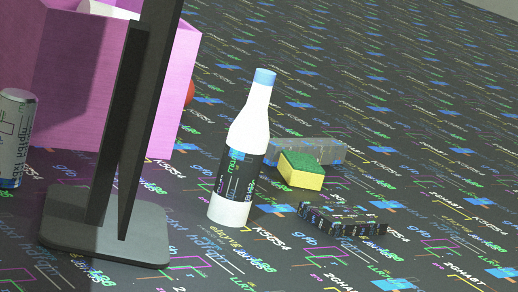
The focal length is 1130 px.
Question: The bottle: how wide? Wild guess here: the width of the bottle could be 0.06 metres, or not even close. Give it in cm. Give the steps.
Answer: Depth ≈ 162.9 cm
Edges: (225, 142), (265, 152)
Size in pixels = √((265 − 225)² + (152 − 142)²) = 41 px
Real size = depth × size in pixels ÷ focal length = 162.9 × 41 ÷ 1130 = 5.9 cm
